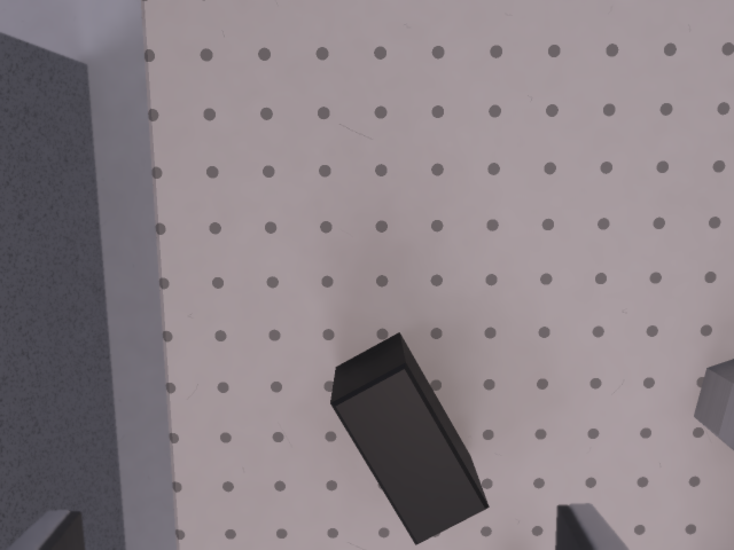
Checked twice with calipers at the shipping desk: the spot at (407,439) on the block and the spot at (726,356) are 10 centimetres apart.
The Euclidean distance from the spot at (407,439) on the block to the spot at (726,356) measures 10 centimetres.
